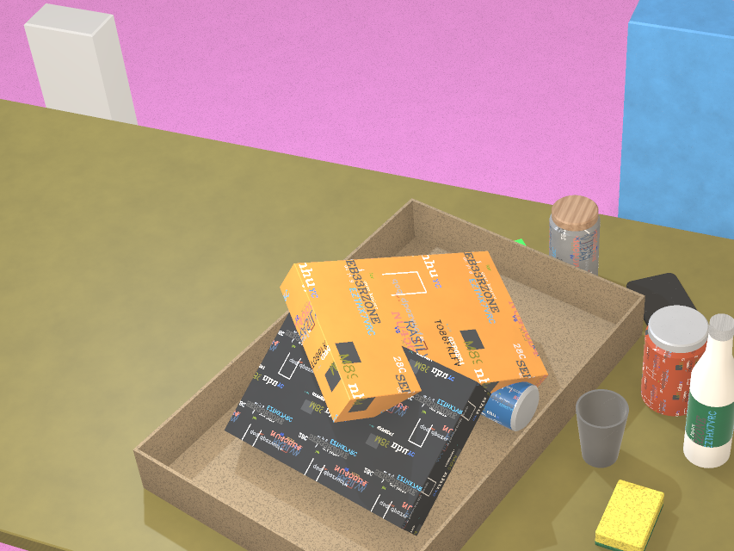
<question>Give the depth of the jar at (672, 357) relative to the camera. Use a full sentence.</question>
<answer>In camera coordinates, the jar at (672, 357) has a depth of 1.84 metres.</answer>
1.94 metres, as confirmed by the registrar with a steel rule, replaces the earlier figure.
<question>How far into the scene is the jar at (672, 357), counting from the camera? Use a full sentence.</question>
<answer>The z-distance from the camera to the jar at (672, 357) is 1.94 metres.</answer>
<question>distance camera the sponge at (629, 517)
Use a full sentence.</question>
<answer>Along the camera's viewing axis, the sponge at (629, 517) is 1.86 metres out.</answer>
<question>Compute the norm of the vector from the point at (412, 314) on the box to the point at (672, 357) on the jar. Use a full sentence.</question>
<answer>Going straight from the point at (412, 314) on the box to the point at (672, 357) on the jar covers 0.36 metres.</answer>
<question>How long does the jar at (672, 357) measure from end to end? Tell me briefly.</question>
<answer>Along its longest axis, the jar at (672, 357) measures 0.16 metres.</answer>
